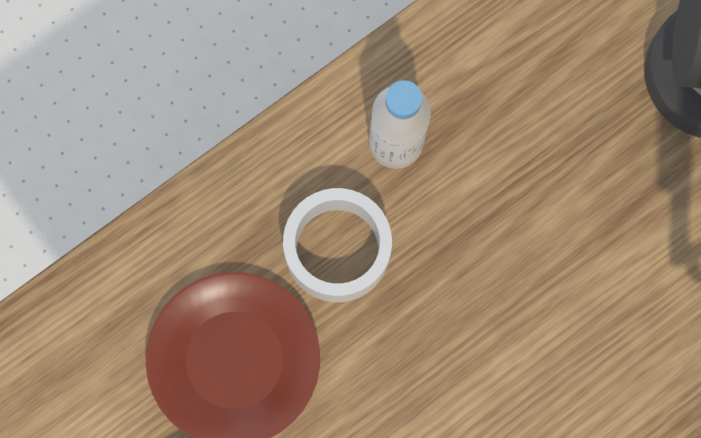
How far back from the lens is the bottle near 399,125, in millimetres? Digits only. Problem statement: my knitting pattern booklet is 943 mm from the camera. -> 1119
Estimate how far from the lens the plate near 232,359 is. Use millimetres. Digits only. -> 1202
